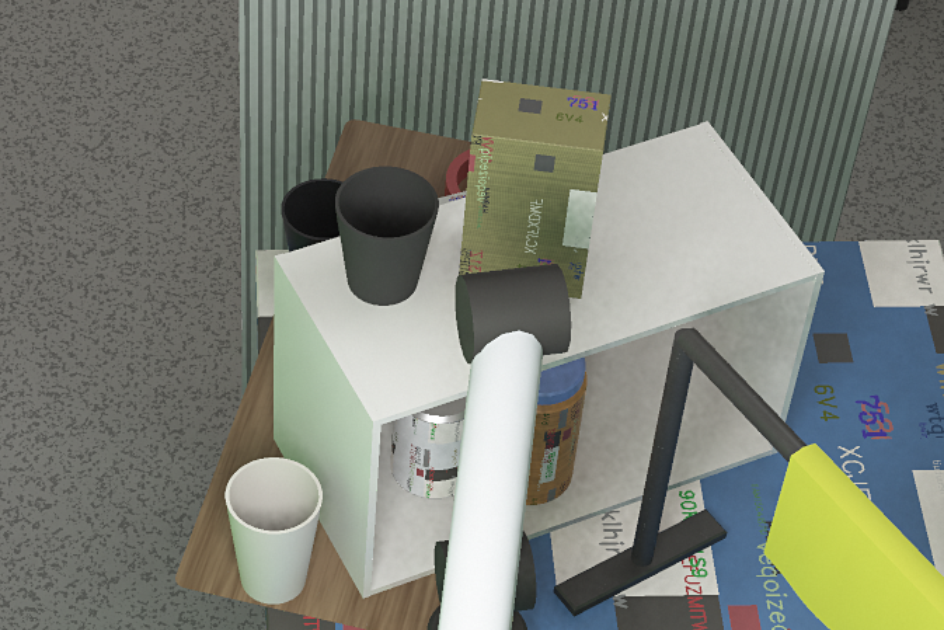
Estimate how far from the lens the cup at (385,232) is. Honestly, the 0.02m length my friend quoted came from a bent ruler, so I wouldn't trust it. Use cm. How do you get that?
Actual span: about 10.8 cm
Endpoints: (387, 167), (387, 305)
Apparent span = 305 - 167 = 138 px
Focal length: about 2480 px
Distance from the camera = focal length * actual span / apparent span = 2480 * 10.8 / 138 = 194.1 cm
